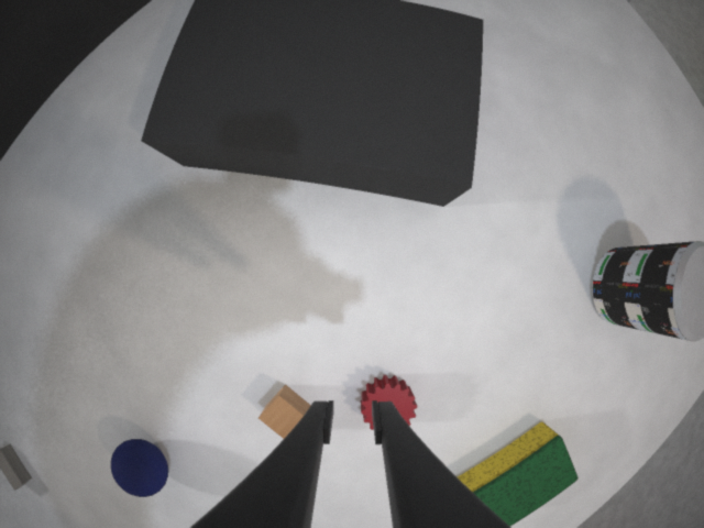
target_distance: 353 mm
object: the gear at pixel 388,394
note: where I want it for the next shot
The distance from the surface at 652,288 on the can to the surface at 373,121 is 231 mm.
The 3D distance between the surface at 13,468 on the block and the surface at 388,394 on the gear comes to 505 mm.
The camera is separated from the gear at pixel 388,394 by 253 mm.
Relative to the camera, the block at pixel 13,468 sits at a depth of 258 mm.
